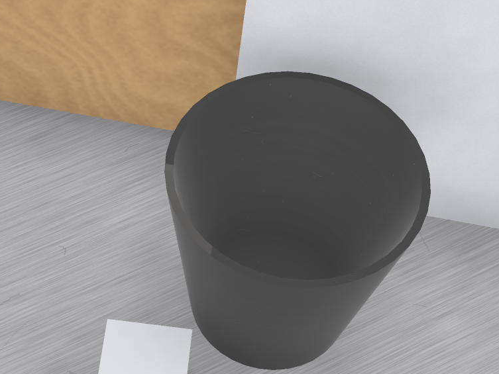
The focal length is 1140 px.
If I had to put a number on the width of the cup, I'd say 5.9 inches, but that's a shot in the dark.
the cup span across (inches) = 3.5
